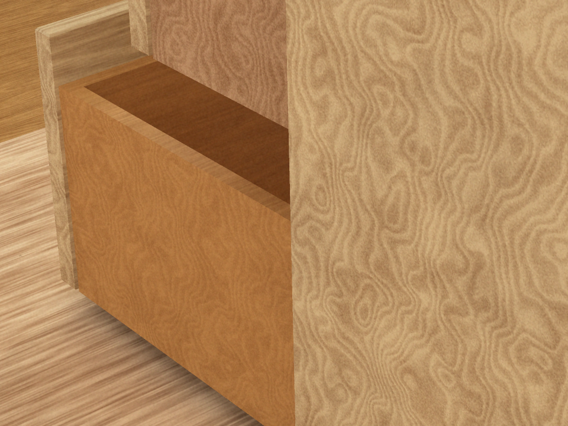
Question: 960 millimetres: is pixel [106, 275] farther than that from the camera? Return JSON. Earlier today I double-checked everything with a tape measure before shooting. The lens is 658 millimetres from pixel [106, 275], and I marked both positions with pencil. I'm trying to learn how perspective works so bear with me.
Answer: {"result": false}

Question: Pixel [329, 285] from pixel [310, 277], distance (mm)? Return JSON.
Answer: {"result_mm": 9}

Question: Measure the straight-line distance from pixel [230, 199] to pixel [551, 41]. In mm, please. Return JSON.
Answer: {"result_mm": 195}

